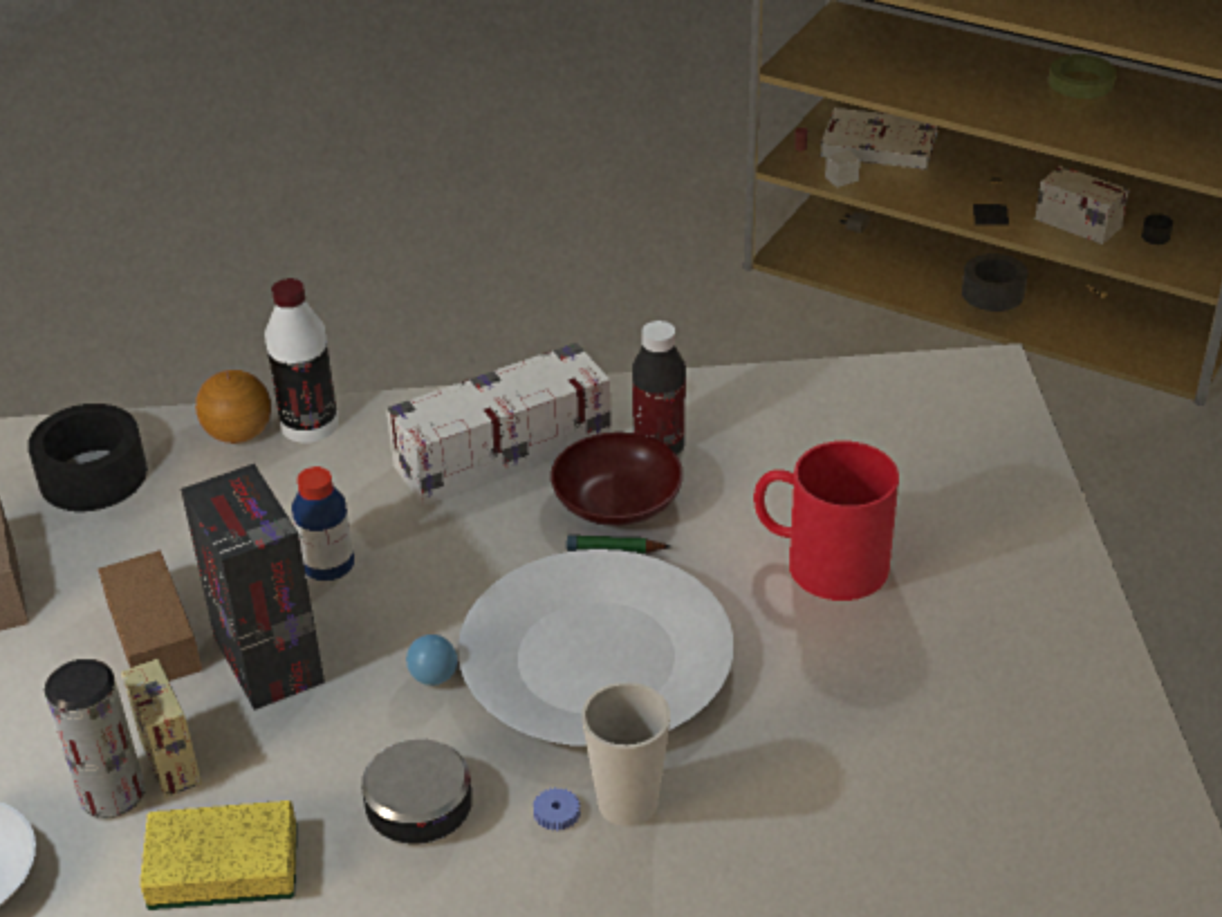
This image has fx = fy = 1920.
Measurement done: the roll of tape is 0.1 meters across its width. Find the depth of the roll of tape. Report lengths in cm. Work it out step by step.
Real size = 10.0 cm (from the question)
Opposite edges: (35, 470), (142, 443)
Size in pixels = √((142 − 35)² + (470 − 443)²) = 110 px
Depth = focal length × real size ÷ size in pixels = 1920 × 10.0 ÷ 110 = 174.5 cm
